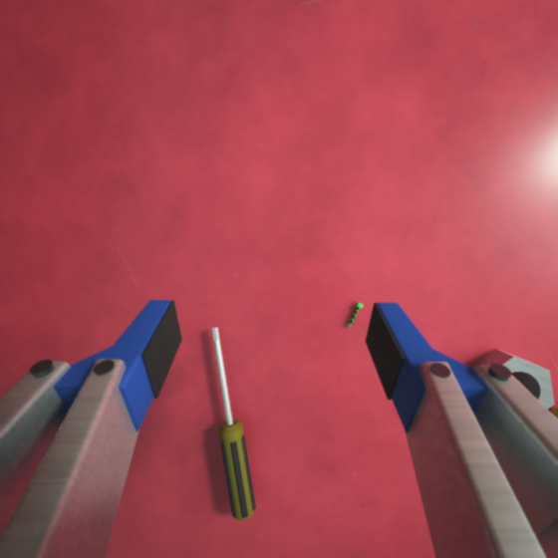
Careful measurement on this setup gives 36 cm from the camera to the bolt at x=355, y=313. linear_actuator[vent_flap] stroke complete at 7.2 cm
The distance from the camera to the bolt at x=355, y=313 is 36 cm.
